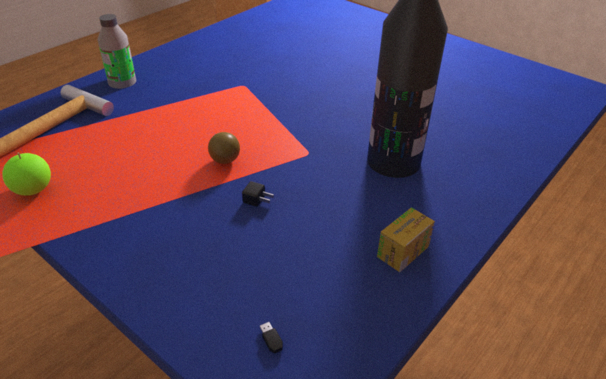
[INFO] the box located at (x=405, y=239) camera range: 26.6 inches
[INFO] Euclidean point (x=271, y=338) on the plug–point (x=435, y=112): 22.6 inches
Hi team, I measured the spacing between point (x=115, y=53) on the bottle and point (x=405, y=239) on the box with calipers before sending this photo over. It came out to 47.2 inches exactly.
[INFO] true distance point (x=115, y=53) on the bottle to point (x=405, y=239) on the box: 47.2 inches
